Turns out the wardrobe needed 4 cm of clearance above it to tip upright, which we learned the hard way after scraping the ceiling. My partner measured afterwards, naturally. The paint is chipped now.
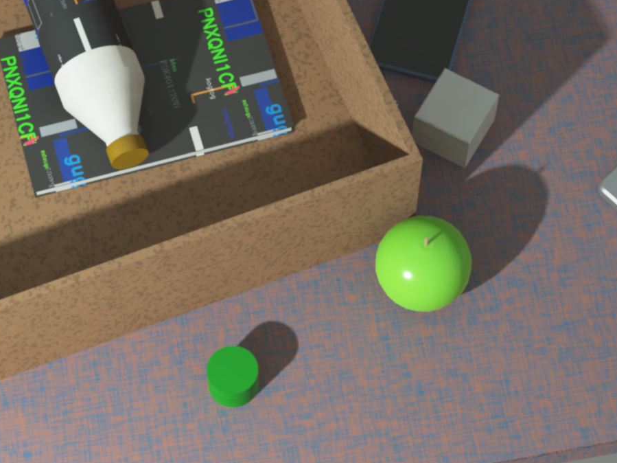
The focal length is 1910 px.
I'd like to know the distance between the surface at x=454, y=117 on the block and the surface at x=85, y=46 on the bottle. 29 cm
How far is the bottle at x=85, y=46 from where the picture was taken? 147 cm
